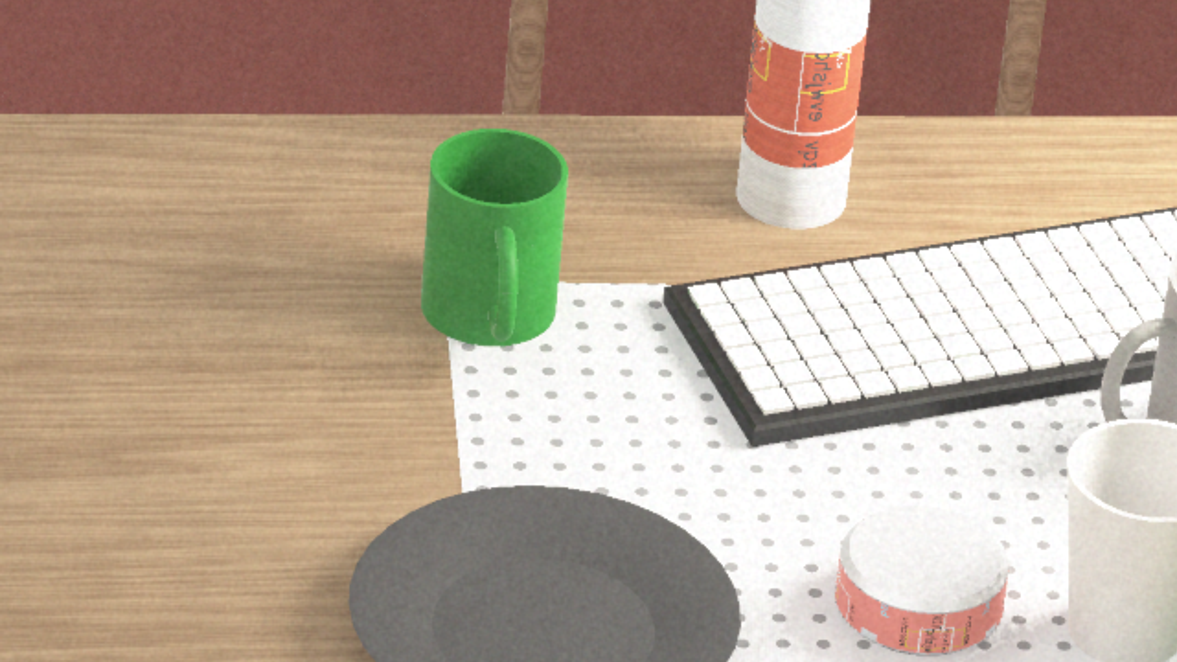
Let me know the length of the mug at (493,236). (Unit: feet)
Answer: approx. 0.4 feet
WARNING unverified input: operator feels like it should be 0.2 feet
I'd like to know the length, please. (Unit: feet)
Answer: approx. 0.4 feet
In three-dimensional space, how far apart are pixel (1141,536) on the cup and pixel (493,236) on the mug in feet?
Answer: approx. 1.3 feet
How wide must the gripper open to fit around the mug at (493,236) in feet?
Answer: approx. 0.2 feet
